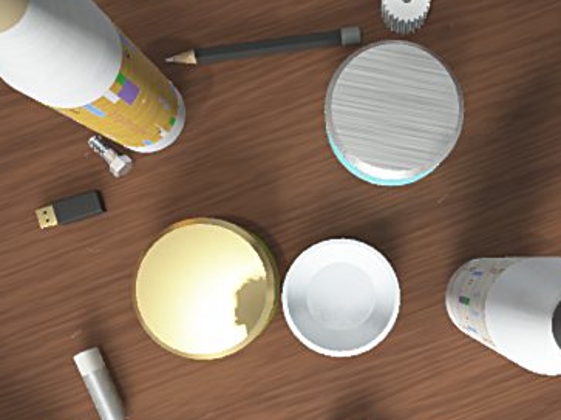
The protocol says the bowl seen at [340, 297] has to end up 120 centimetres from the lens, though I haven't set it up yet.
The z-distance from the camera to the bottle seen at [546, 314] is 18.7 centimetres.
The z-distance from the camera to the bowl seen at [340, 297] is 32.8 centimetres.
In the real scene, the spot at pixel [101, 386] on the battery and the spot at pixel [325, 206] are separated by 18.2 centimetres, point to point.
